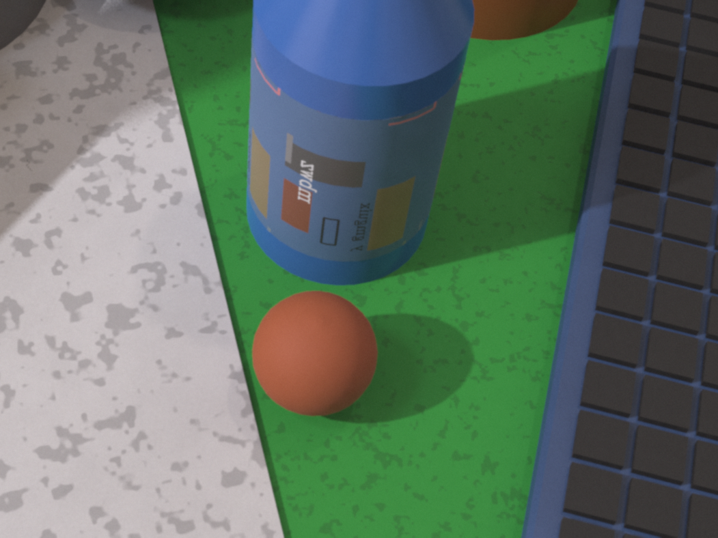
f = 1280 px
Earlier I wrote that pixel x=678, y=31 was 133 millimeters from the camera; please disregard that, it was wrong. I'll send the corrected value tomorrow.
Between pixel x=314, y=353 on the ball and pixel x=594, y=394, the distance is 94 millimeters.
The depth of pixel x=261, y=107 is 395 millimeters.
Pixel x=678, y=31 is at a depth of 509 millimeters.
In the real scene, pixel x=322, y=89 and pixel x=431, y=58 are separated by 32 millimeters, point to point.
